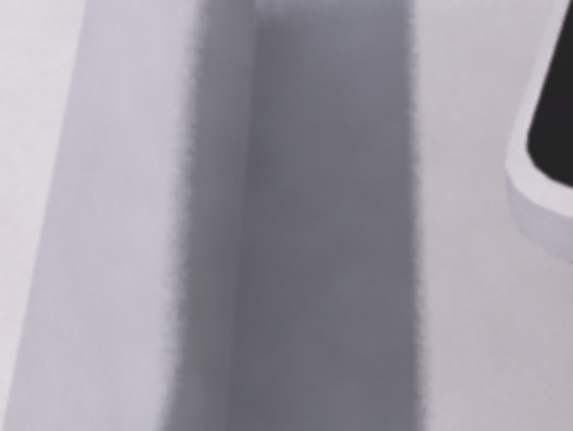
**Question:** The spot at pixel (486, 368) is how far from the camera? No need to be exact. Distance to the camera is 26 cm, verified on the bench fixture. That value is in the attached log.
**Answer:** 26 cm

